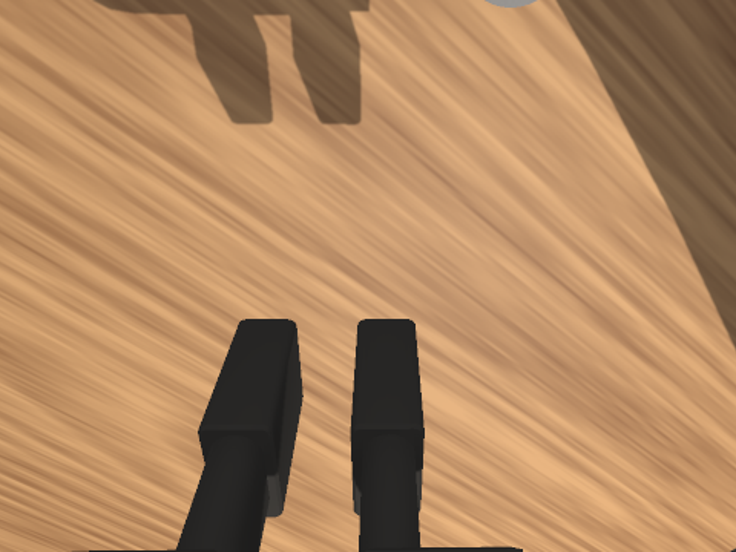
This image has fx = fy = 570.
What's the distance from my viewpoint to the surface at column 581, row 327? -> 19 cm from the camera.
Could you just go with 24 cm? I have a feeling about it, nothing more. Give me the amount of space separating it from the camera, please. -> Roughly 19 cm from the viewpoint.
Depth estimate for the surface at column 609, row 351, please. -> Estimated at 19 cm.
